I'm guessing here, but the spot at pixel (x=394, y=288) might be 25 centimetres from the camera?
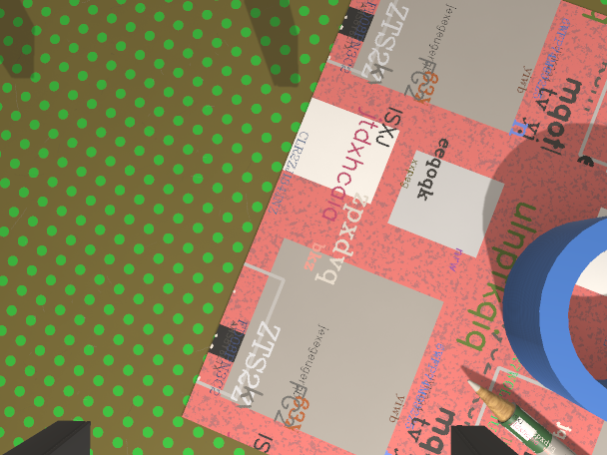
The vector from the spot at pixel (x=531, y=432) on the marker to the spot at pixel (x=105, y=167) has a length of 28 centimetres.
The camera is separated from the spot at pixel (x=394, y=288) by 28 centimetres.
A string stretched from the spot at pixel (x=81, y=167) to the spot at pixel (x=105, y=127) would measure 3 centimetres.
